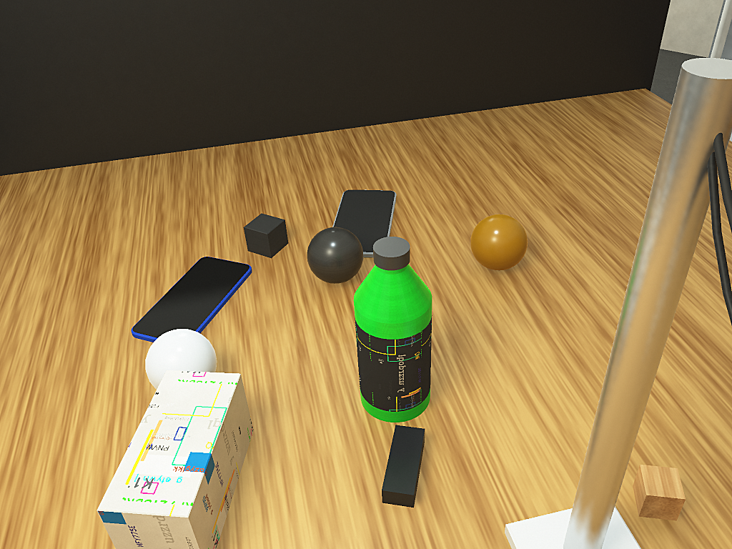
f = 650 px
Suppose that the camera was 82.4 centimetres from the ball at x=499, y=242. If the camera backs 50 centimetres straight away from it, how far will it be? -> 132.4 centimetres
